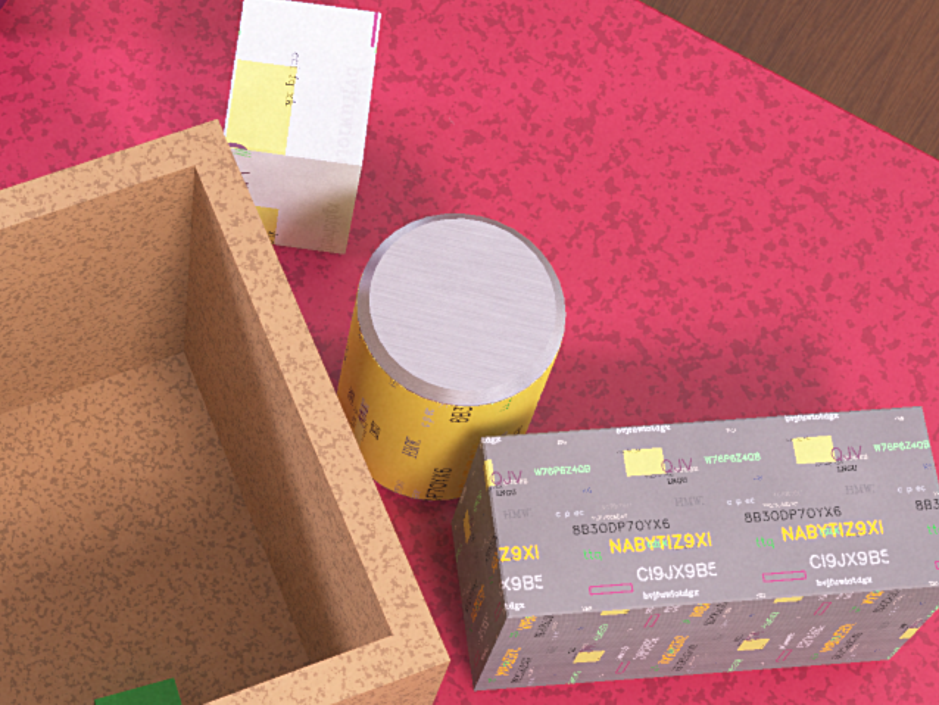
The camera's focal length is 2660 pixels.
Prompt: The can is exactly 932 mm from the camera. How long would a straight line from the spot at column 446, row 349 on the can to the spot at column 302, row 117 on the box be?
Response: 118 mm.

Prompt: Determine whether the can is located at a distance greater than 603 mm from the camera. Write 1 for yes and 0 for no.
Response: 1

